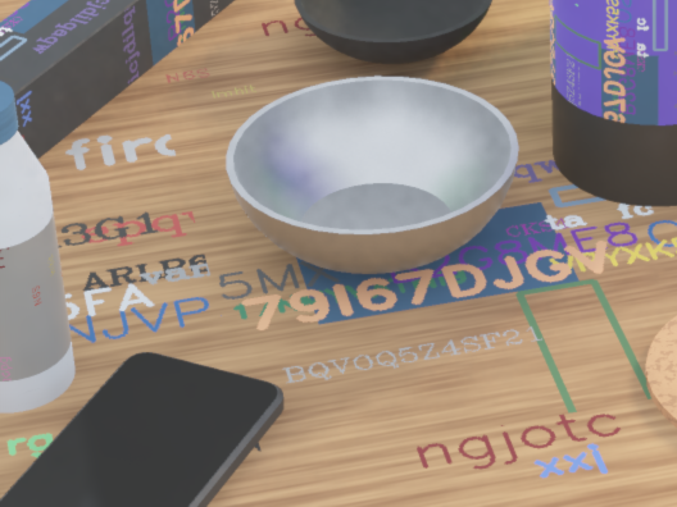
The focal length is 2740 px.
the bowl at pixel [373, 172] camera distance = 1150 millimetres
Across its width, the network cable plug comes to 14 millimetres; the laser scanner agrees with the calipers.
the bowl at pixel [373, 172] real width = 114 millimetres
